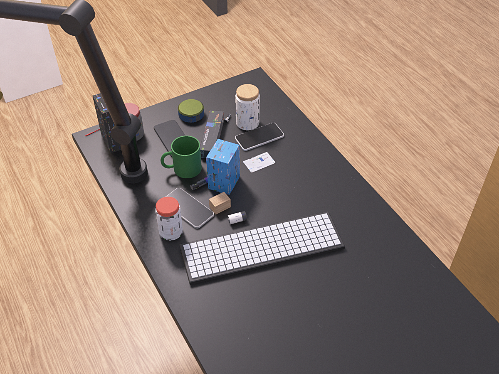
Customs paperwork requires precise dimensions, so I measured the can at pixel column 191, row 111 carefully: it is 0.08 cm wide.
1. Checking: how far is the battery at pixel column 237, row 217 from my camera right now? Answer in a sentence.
The camera is 1.84 m from the battery at pixel column 237, row 217.
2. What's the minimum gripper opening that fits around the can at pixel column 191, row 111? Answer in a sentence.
That 0.08 cm doesn't fit this picture. I'd estimate 0.08 m.
